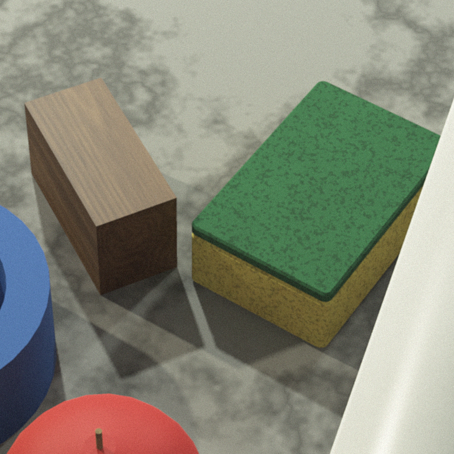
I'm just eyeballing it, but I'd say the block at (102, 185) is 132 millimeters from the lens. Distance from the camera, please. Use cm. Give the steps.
Physical size: about 9.3 cm
Edge pixels: (52, 93), (154, 274)
Size in the image = sqrt((154 - 52)^2 + (274 - 93)^2) = 208 px
Focal length: about 1750 px
Depth = focal length * physical size / size in the image = 1750 * 9.3 / 208 = 78.2 cm
